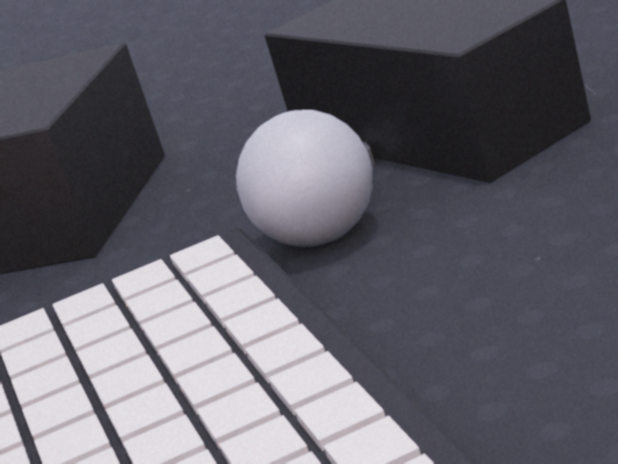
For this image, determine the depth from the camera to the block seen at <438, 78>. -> 438mm
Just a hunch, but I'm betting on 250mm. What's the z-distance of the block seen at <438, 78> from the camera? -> 438mm
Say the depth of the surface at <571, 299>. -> 362mm
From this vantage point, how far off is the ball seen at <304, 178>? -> 411mm
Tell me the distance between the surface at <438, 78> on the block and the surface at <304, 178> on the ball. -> 60mm
